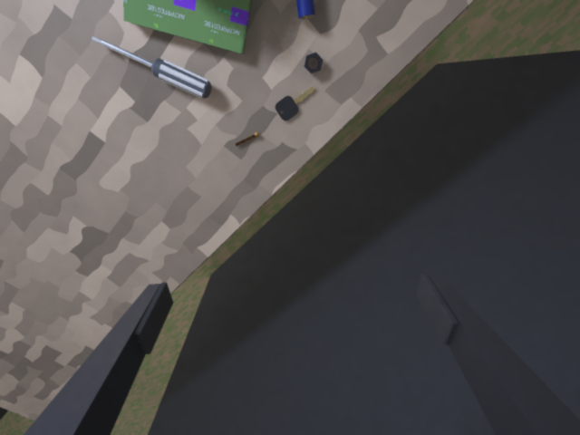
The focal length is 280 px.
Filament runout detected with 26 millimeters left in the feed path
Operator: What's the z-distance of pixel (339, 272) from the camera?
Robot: Approx. 630 millimeters
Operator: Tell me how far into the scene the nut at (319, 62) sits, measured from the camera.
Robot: Approx. 323 millimeters
